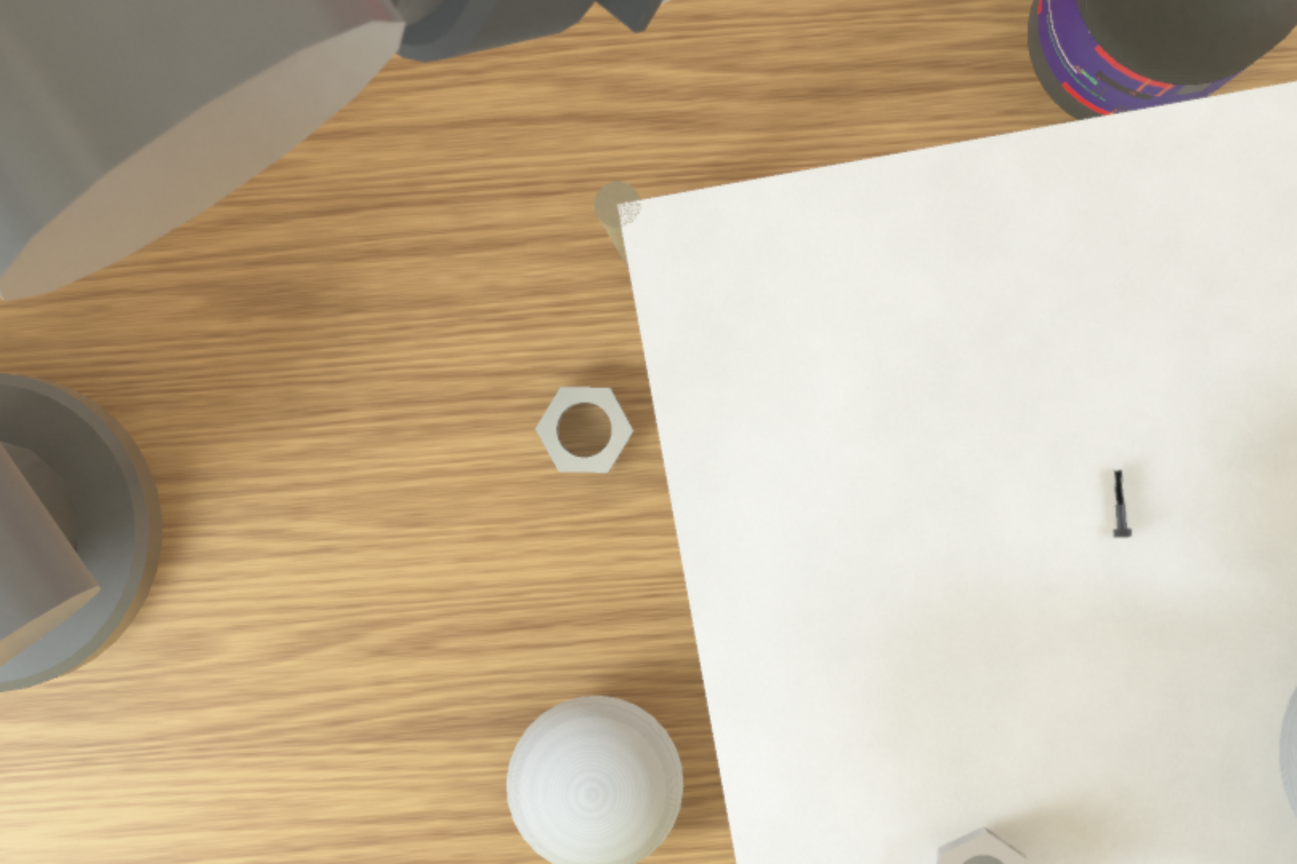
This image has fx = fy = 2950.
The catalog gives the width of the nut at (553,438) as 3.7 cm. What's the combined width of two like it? Going by the figure you gave, it's 7.4 cm.
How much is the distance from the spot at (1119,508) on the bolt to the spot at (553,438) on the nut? 31.4 cm
